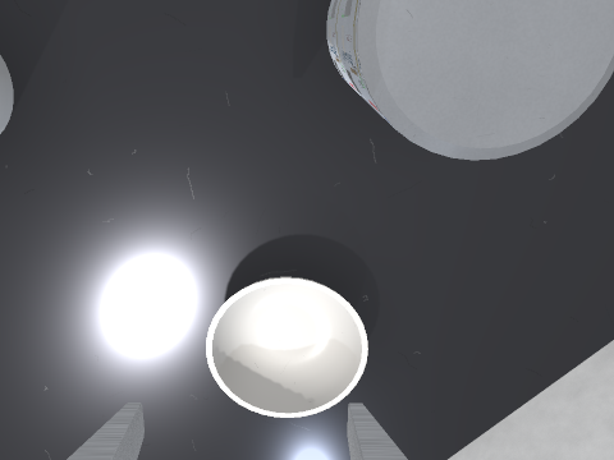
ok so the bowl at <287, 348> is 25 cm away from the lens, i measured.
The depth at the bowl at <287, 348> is 25 cm.
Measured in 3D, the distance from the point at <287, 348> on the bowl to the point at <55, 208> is 12 cm.
